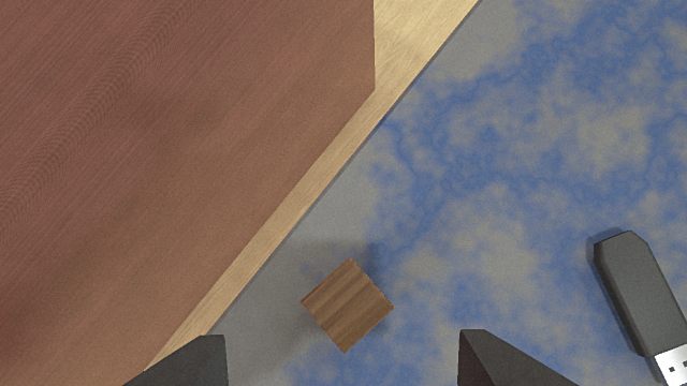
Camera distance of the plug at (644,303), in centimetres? 18 centimeters
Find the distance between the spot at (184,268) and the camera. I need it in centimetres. 77.9 centimeters
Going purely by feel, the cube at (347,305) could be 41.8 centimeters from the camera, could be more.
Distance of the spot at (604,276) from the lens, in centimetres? 18.5 centimeters
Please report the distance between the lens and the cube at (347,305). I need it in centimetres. 17.3 centimeters
